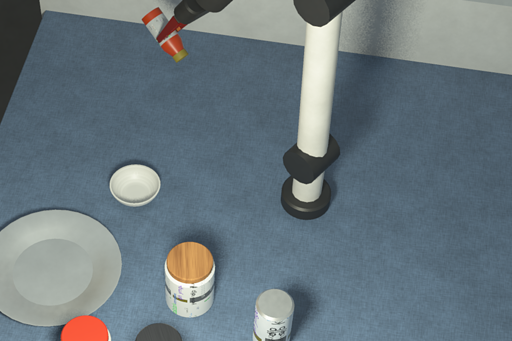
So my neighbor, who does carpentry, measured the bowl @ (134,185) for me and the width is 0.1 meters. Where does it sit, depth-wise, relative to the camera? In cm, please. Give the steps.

True span = 10.0 cm (your figure)
Opposite edges: (109, 185), (159, 185)
Span in pixels = 159 - 109 = 50 px
Focal length: about 1100 px
Depth = focal length * true span / span in pixels = 1100 * 10.0 / 50 = 220.0 cm
